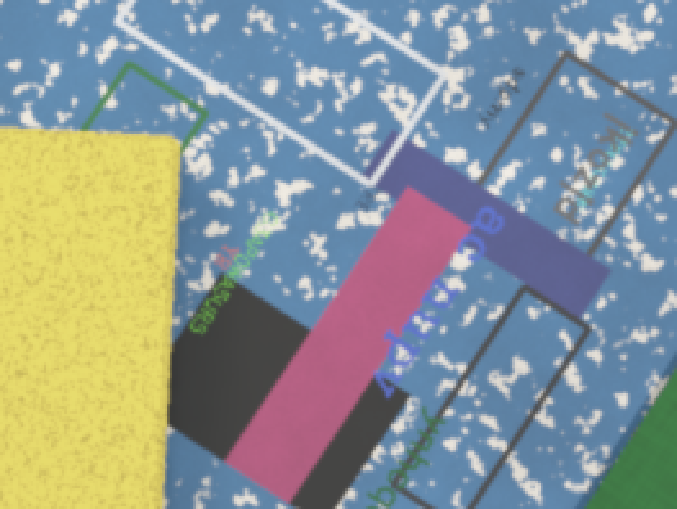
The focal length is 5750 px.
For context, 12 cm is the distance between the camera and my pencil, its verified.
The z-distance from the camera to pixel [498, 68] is 150 cm.
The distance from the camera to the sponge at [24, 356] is 145 cm.
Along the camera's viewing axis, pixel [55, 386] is 145 cm out.
